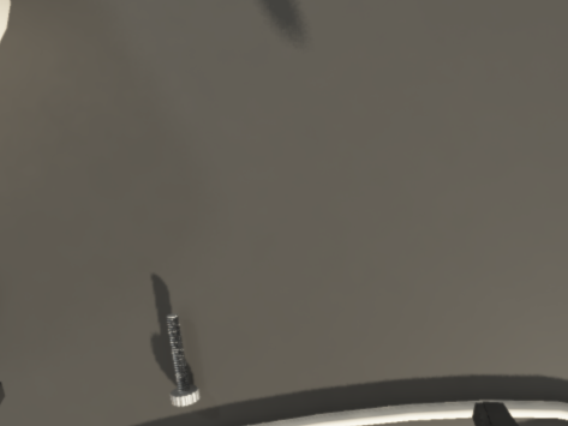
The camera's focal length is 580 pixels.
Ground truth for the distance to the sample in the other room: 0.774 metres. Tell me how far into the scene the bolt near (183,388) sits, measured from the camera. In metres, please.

0.193

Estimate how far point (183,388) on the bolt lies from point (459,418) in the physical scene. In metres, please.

0.09

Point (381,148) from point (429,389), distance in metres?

0.078

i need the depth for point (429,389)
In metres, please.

0.185

